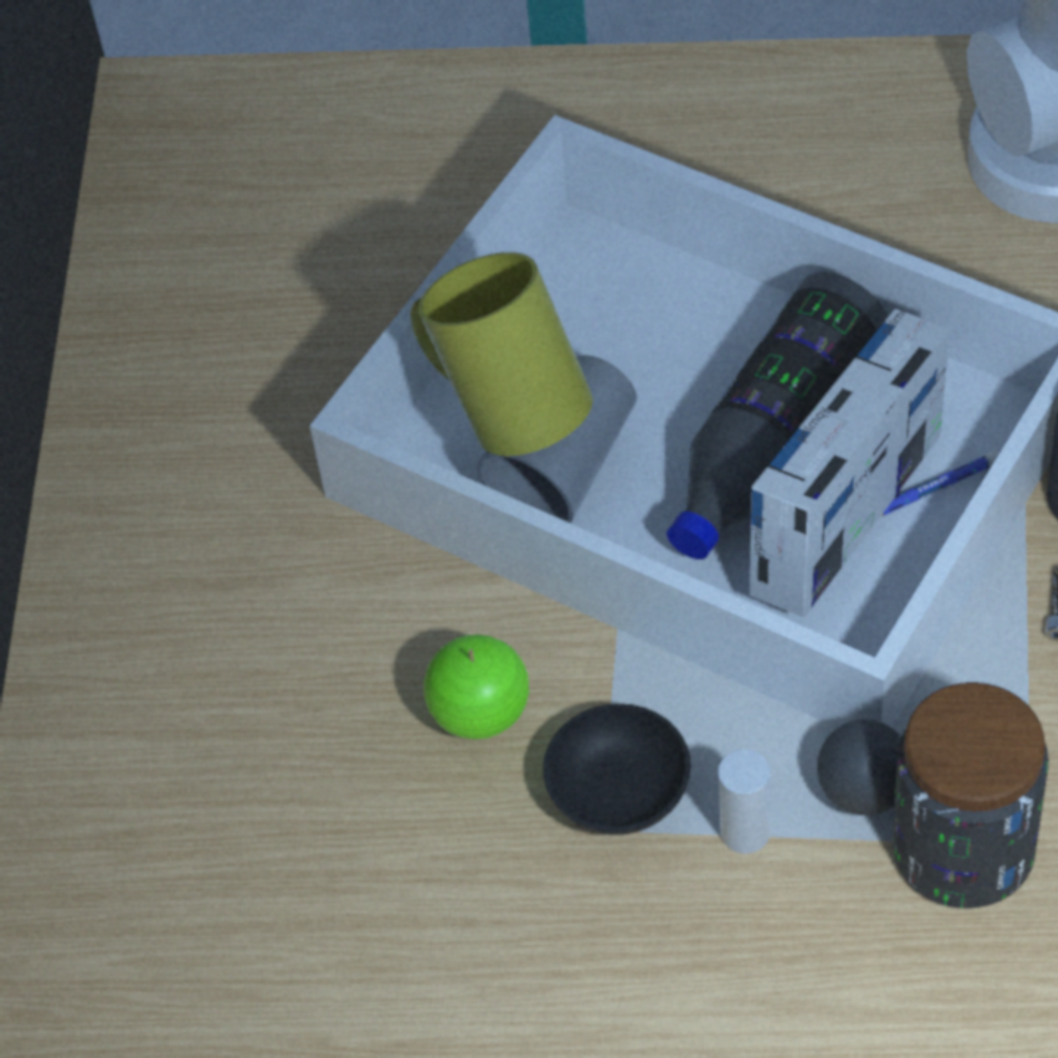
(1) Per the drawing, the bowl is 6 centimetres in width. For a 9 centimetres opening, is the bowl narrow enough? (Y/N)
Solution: Y.
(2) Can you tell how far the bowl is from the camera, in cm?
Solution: Around 122 centimetres.
